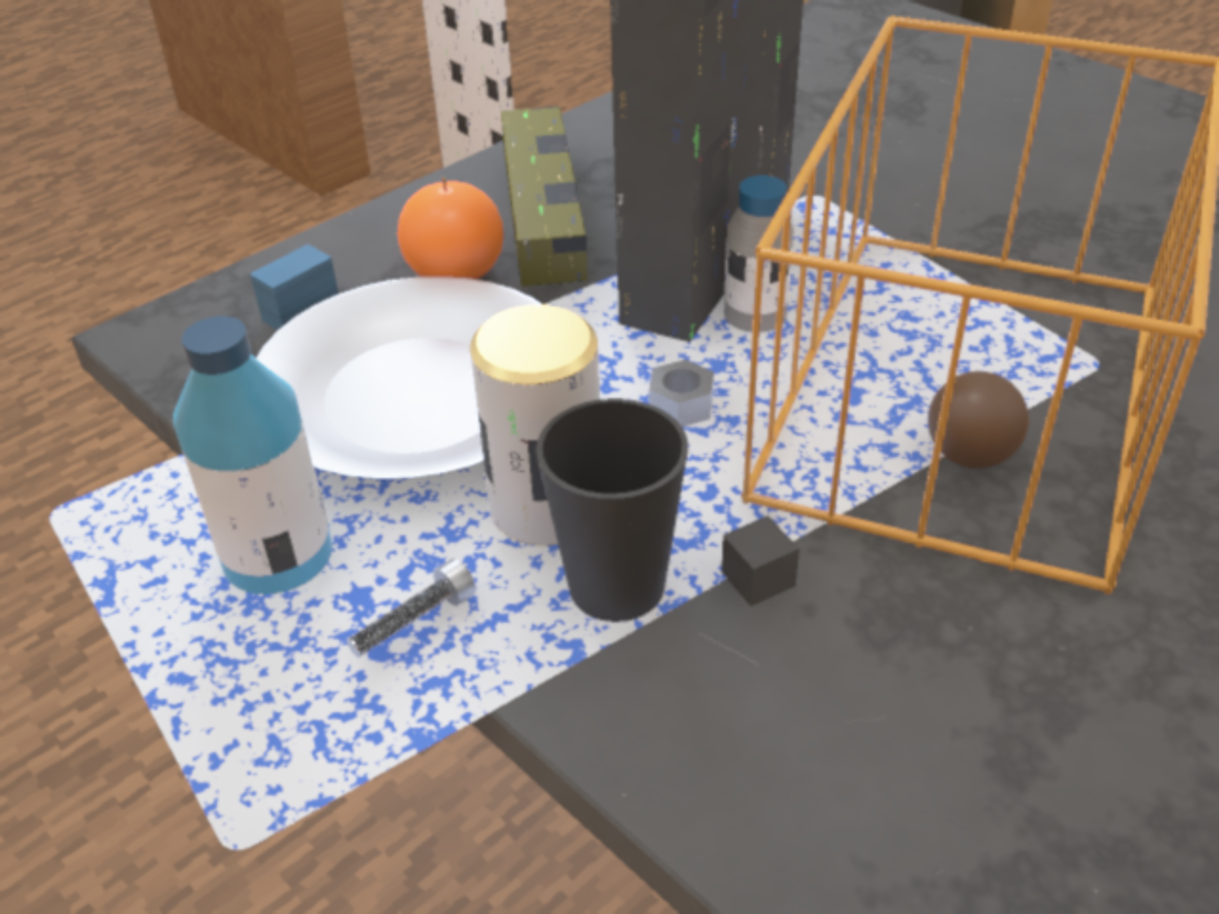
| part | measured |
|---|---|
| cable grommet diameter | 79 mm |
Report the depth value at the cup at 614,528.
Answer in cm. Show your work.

Actual size ≈ 11.3 cm
Opposite edges: (600, 400), (650, 609)
Size in pixels = √((650 − 600)² + (609 − 400)²) = 215 px
Focal length ≈ 1250 px
Distance = focal length × actual size / size in pixels = 1250 × 11.3 / 215 = 65.7 cm
